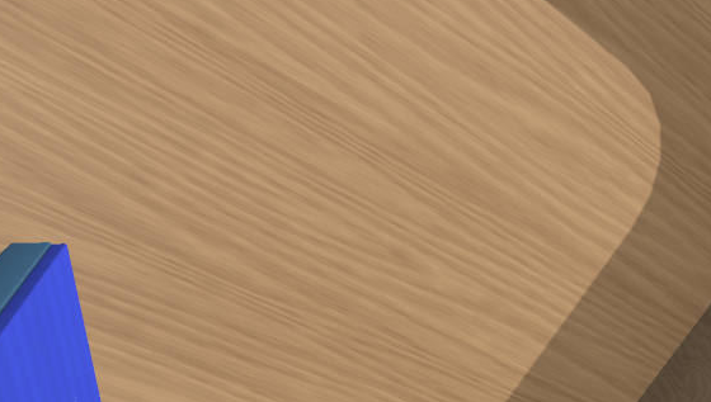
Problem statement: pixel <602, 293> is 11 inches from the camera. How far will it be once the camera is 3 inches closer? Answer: 8 inches.
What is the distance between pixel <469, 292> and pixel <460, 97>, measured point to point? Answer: 2.4 inches.
